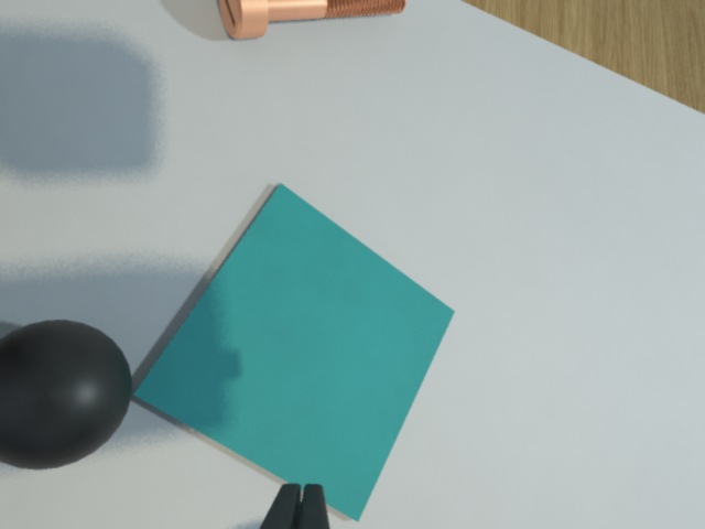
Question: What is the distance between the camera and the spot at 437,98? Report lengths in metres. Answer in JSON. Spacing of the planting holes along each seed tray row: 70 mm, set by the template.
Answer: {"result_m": 0.243}

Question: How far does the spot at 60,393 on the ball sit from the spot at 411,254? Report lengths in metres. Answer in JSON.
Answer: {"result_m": 0.141}

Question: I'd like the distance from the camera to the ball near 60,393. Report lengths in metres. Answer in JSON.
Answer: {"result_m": 0.123}

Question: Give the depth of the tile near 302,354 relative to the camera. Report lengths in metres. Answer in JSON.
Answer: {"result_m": 0.187}

